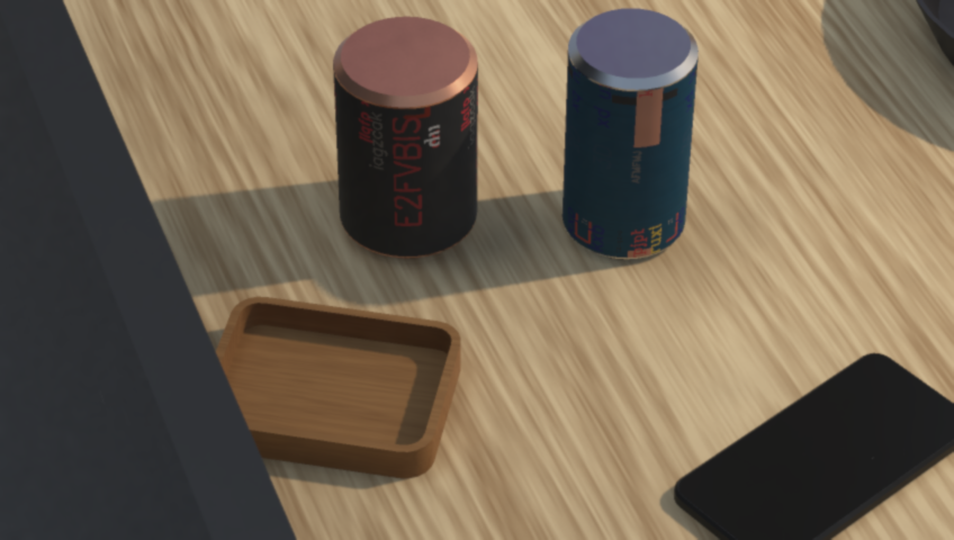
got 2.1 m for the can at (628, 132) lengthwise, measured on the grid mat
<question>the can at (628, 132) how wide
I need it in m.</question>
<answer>approx. 0.07 m</answer>
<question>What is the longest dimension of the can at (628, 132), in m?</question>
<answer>Roughly 0.13 m. The 2.1 m figure must have the wrong number or unit.</answer>
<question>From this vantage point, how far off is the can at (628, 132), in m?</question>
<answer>approx. 1.31 m</answer>
